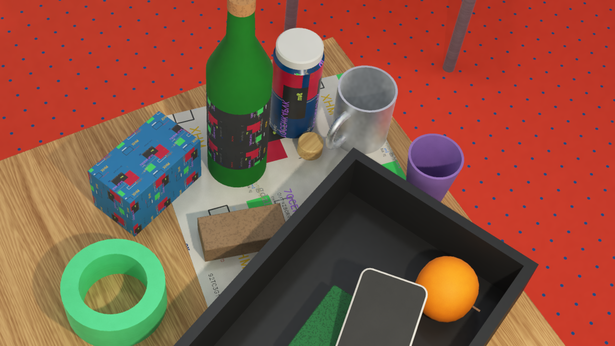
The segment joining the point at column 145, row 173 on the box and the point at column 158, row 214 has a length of 3 inches.
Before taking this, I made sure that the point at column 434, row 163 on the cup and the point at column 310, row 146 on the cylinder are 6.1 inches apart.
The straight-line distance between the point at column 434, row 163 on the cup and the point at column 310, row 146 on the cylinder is 6.1 inches.
